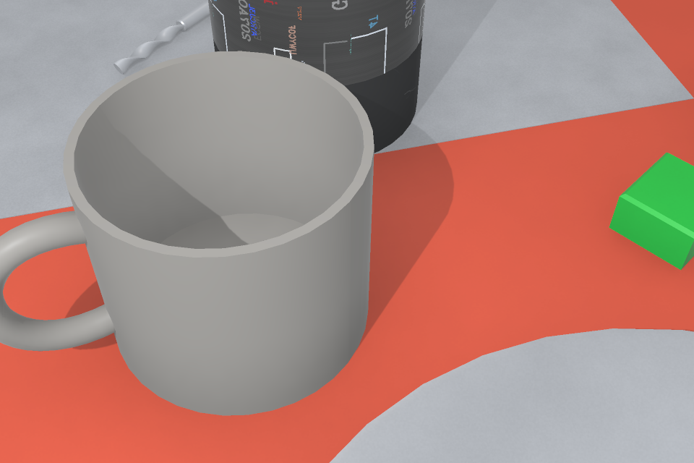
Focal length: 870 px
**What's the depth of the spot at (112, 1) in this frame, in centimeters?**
Approx. 44.5 centimetres.

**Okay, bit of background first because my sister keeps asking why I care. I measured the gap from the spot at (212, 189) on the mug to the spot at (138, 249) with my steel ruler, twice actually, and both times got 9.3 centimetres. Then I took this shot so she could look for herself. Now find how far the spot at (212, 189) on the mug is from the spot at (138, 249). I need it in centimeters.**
9.3 centimetres.

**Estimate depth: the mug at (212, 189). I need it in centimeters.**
Approx. 30.2 centimetres.

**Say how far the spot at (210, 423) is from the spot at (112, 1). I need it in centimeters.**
Approx. 23.8 centimetres.

